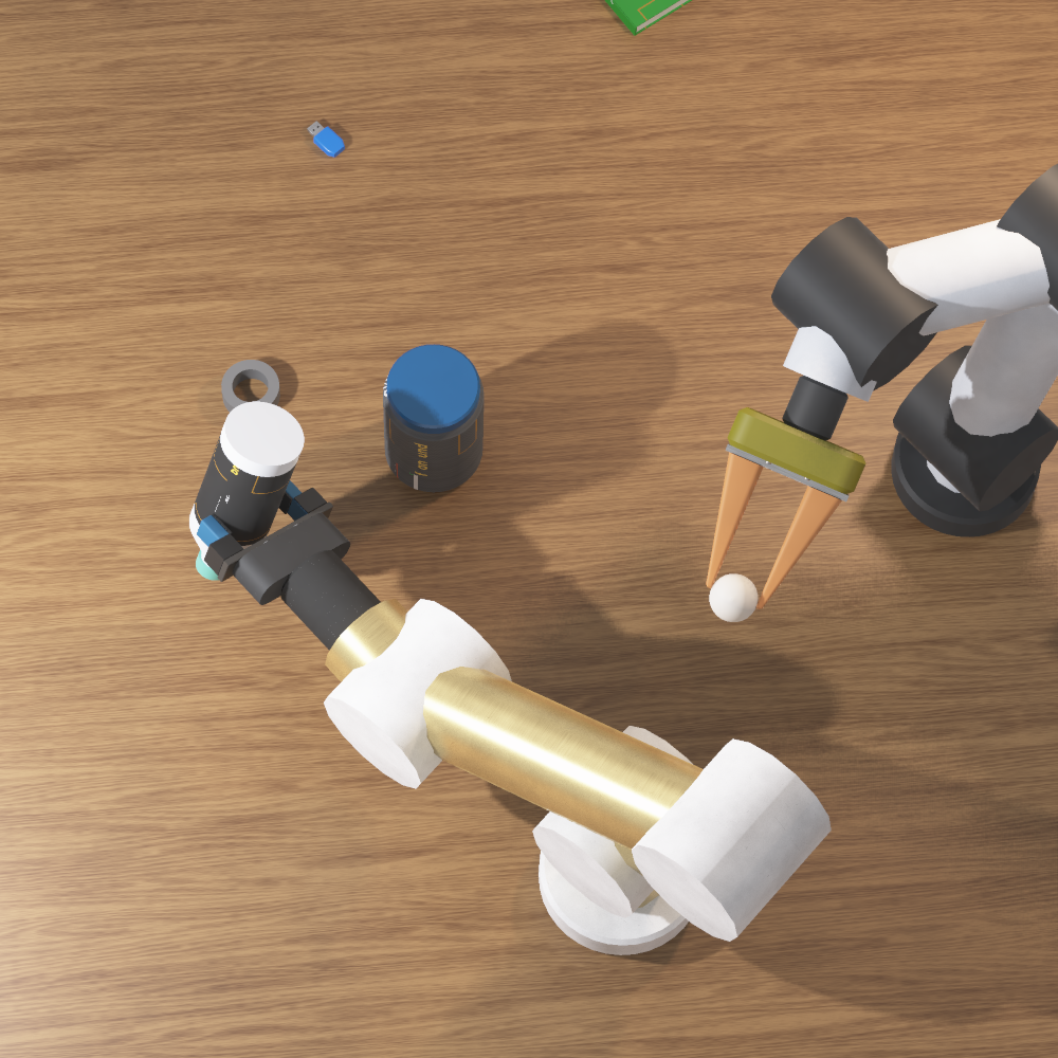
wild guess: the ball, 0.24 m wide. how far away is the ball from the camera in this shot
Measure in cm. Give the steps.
Actual span: about 3.8 cm
Edge pixels: (710, 597), (756, 597)
Span in the image = 756 - 710 = 46 px
Focal length: about 3870 px
Distance from the camera = focal length * actual span / span in the image = 3870 * 3.8 / 46 = 319.7 cm
